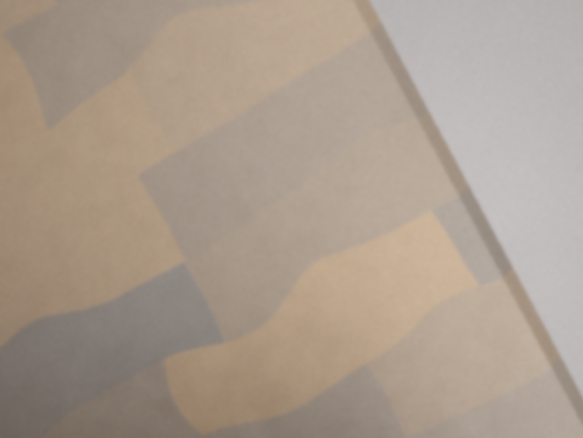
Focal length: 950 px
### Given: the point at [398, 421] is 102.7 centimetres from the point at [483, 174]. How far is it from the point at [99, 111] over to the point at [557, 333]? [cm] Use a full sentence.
A straight line from the point at [99, 111] to the point at [557, 333] would be 111.9cm long.

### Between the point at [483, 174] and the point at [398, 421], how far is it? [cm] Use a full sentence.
The point at [398, 421] and the point at [483, 174] are 102.7cm apart.

